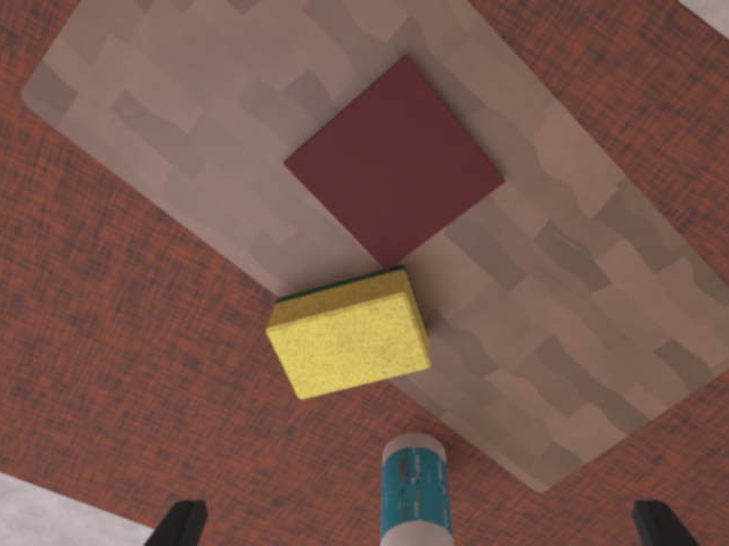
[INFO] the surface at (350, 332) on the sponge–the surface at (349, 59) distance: 15.8 cm
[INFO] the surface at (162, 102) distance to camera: 35.4 cm
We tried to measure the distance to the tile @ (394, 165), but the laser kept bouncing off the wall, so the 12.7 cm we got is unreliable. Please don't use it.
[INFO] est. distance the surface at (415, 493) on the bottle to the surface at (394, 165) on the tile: 21.8 cm
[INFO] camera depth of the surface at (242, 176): 37.3 cm
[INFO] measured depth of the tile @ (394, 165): 35.9 cm
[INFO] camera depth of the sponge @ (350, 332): 37.6 cm
